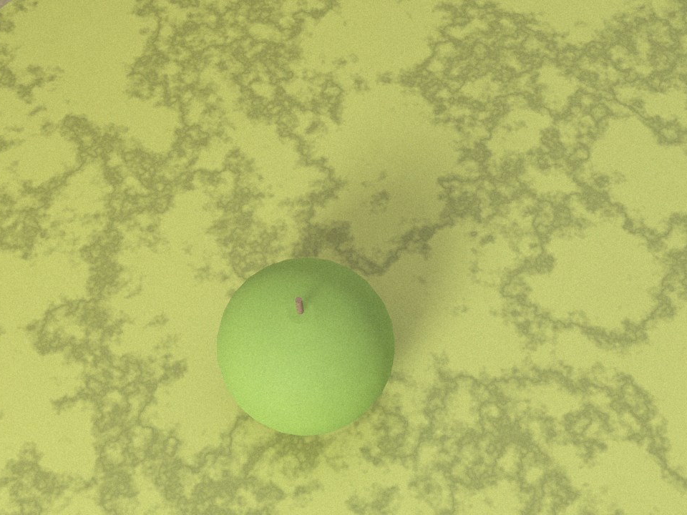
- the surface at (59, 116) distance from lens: 56.4 cm
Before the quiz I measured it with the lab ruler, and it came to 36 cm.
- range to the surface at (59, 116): 36 cm
